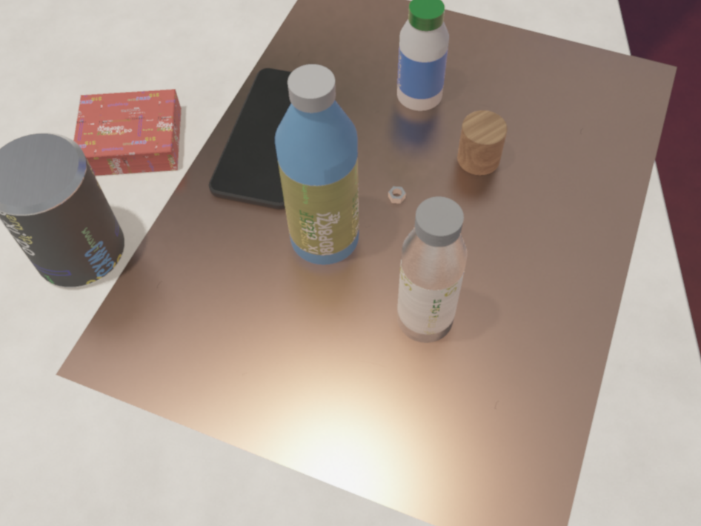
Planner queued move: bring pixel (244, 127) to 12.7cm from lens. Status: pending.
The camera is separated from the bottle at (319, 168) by 51.1cm.
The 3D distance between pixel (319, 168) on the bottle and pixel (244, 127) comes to 19.9cm.
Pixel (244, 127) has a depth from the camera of 68.5cm.
